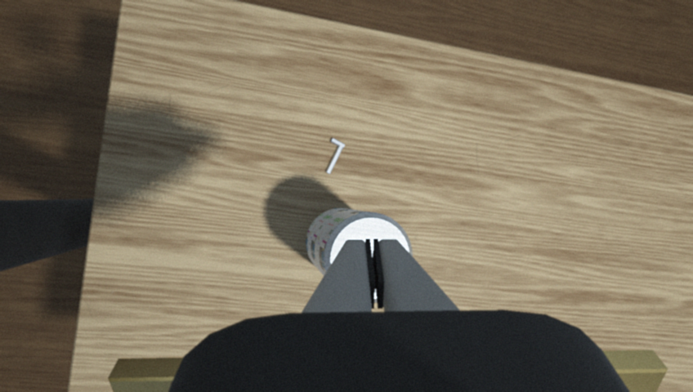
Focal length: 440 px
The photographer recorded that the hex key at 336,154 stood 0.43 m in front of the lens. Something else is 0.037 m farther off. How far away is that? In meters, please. 0.467 m.
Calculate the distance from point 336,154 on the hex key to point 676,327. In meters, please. 0.452 m.
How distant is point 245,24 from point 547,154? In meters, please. 0.344 m.
